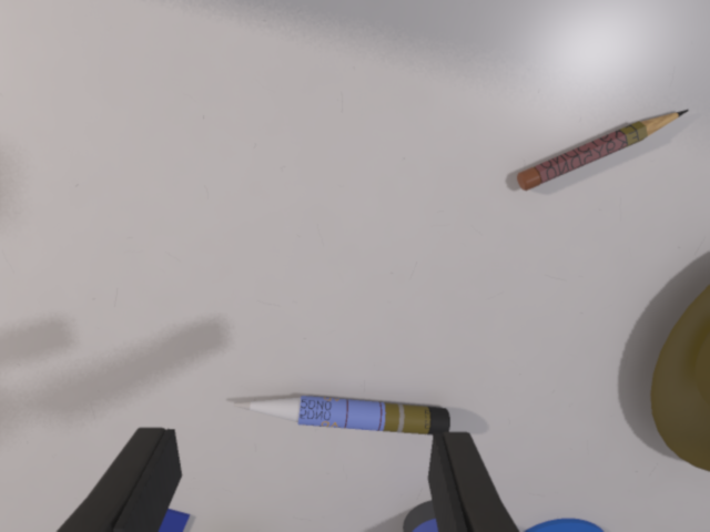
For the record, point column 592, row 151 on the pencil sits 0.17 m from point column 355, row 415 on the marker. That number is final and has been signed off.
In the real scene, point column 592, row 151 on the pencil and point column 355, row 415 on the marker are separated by 0.17 m, point to point.
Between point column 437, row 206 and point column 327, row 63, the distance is 0.08 m.
